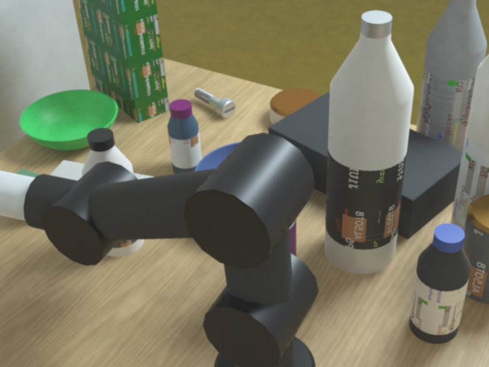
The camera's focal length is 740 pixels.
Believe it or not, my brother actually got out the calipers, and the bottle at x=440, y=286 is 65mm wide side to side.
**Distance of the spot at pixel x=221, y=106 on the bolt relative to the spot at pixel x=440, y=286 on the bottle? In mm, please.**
648mm.

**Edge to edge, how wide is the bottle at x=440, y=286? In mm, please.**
65mm.

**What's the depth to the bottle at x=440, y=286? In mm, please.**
930mm.

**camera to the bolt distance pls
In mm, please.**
1419mm.

